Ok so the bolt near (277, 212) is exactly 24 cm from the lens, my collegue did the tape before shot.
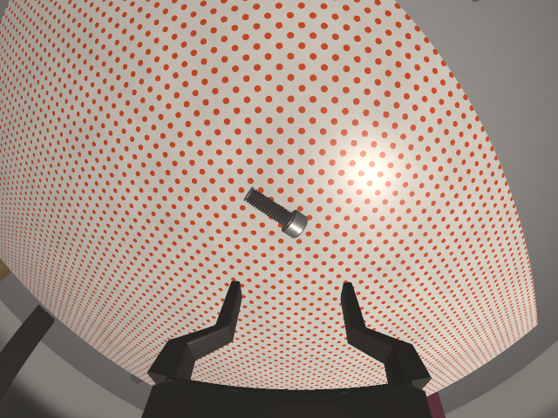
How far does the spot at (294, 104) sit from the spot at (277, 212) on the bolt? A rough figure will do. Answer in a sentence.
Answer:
It comes to 10 cm.
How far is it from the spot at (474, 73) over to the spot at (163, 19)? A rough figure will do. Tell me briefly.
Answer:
Straight line: 127 cm.
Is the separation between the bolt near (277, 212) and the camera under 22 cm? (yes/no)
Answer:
no
